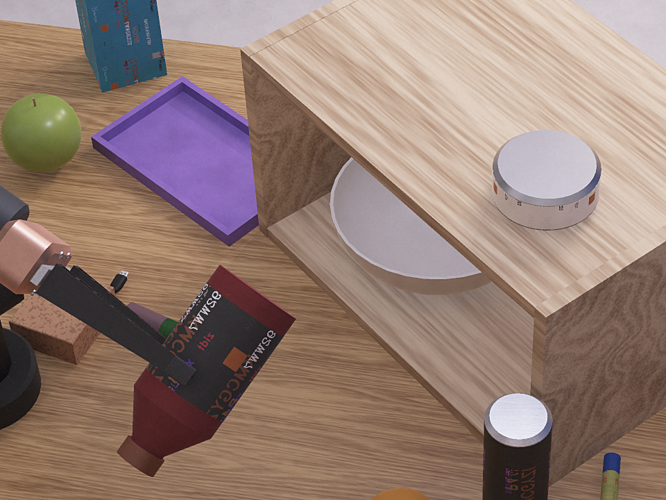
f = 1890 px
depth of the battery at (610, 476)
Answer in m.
1.56 m

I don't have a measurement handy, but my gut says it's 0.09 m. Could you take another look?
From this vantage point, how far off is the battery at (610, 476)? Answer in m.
1.56 m

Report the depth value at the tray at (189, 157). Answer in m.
1.87 m

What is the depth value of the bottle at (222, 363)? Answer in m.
1.24 m

